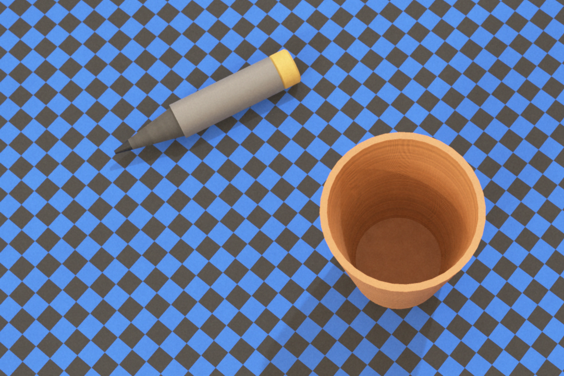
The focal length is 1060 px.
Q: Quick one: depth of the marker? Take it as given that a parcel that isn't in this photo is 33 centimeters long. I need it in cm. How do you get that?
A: Real size ≈ 10.1 cm
Edges: (114, 152), (295, 64)
Size in pixels = √((295 - 114)² + (152 - 64)²) = 201 px
Distance = focal length × real size / size in pixels = 1060 × 10.1 / 201 = 53.3 cm
